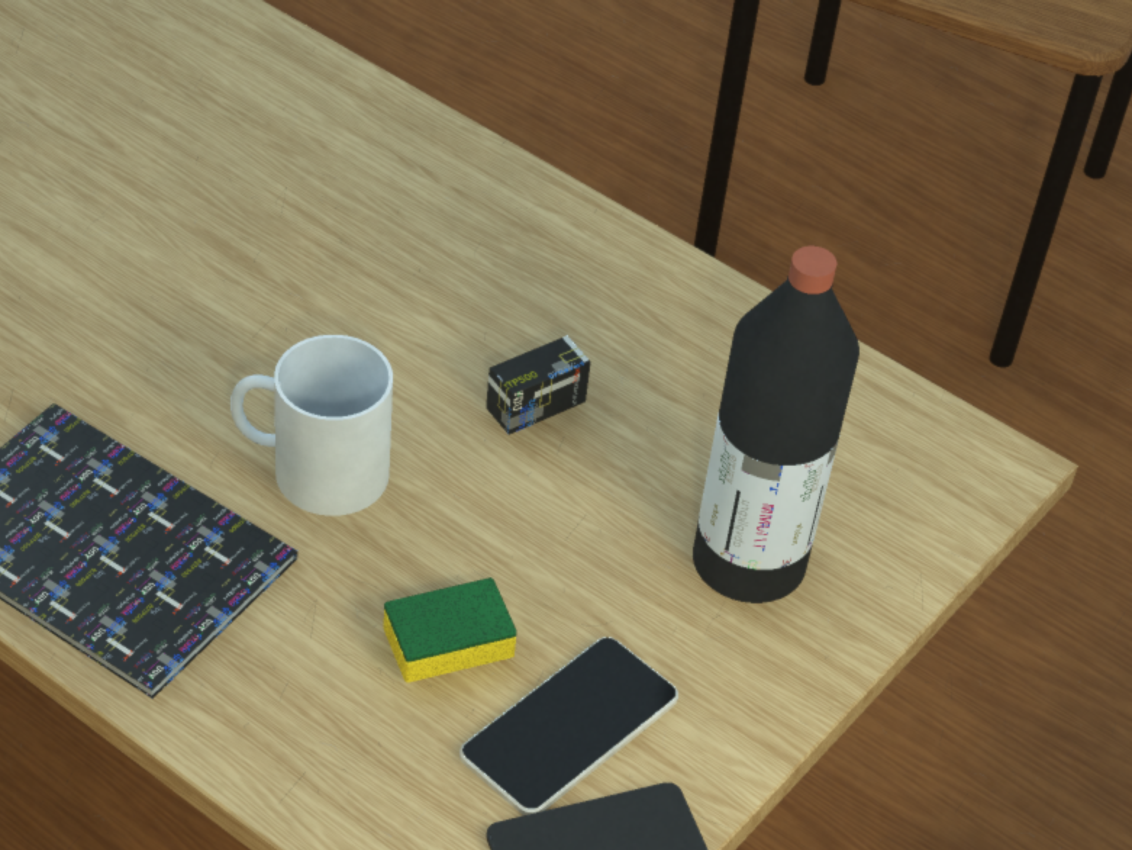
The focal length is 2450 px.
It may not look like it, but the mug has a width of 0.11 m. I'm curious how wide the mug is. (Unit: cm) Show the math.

Real size ≈ 11.0 cm (from the question)
No estimate is needed, so the answer is 11.0 cm.
